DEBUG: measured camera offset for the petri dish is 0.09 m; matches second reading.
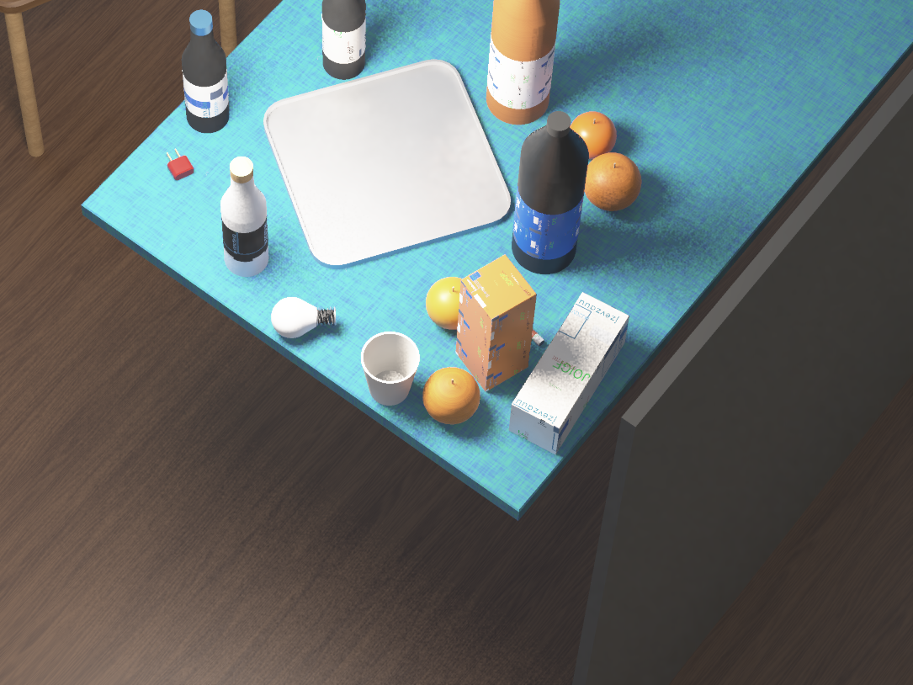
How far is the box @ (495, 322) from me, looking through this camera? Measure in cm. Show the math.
Real span: about 9.8 cm
Edge pixels: (457, 320), (531, 325)
Apparent span = sqrt((531 - 457)^2 + (325 - 320)^2) = 74 px
Focal length: about 2890 px
Depth = focal length * real span / apparent span = 2890 * 9.8 / 74 = 382.7 cm
